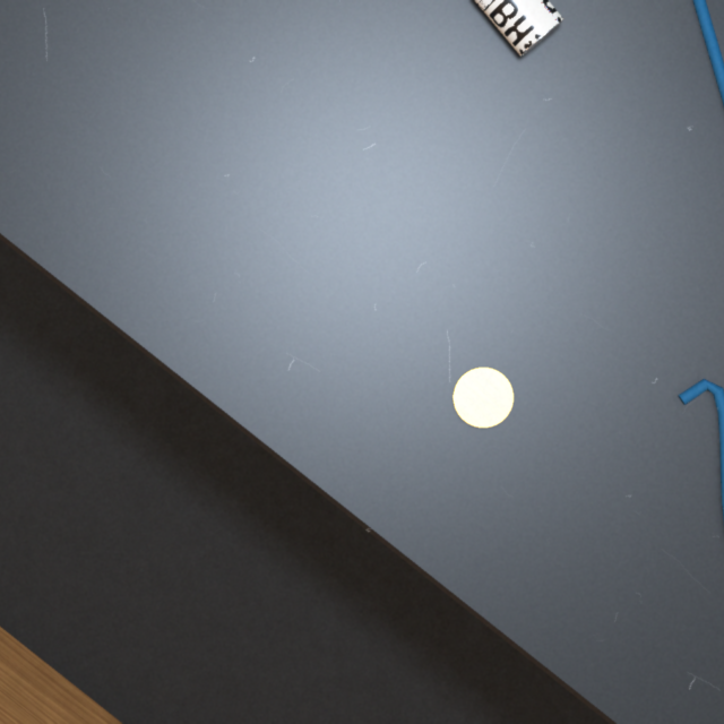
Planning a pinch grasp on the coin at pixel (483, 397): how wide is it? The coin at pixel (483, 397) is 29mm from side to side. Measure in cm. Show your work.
Real span = 2.9 cm (as stated)
There's nothing to calculate: the width is 2.9 cm.
